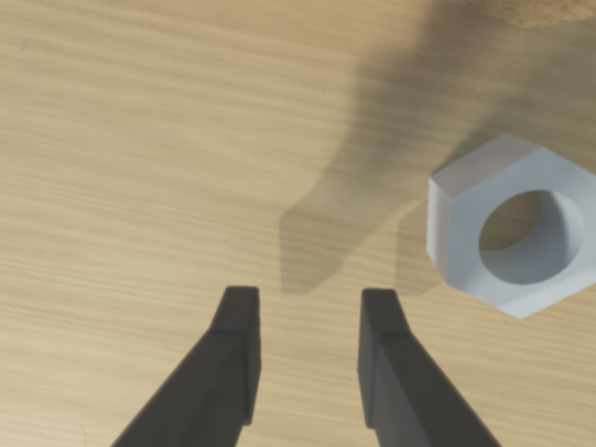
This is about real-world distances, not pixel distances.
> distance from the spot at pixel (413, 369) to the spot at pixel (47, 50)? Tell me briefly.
About 11.5 cm, straight-line.
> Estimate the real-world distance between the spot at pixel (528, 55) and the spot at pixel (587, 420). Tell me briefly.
About 12.3 cm apart.
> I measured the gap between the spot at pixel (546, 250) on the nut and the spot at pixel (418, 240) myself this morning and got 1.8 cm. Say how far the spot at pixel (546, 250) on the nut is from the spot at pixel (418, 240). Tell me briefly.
Straight line: 1.8 cm.
